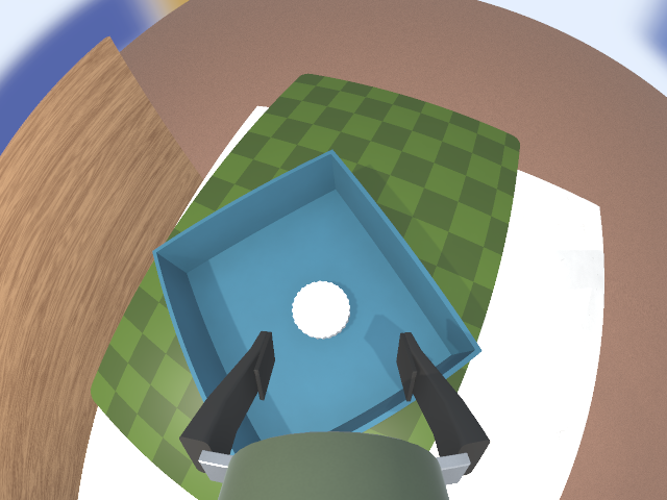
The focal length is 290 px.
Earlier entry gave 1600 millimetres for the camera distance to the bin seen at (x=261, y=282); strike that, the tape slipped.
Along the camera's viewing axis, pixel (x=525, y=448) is 203 millimetres out.
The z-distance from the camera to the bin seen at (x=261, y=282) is 294 millimetres.
